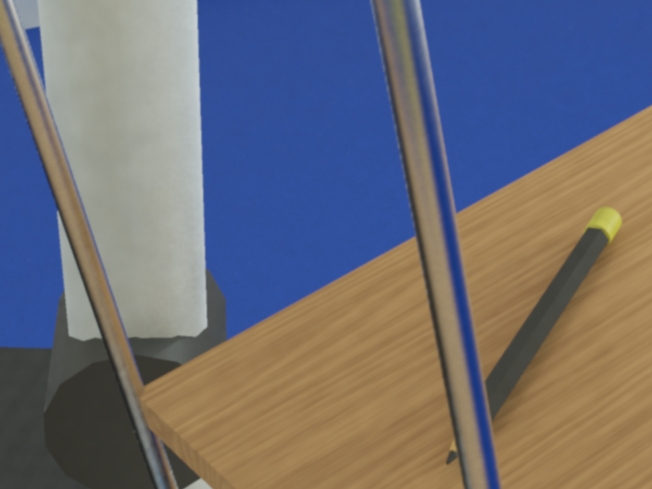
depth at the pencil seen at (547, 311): 51.4 centimetres
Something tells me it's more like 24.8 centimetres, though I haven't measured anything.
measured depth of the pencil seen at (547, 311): 51.4 centimetres
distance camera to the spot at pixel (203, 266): 78.8 centimetres
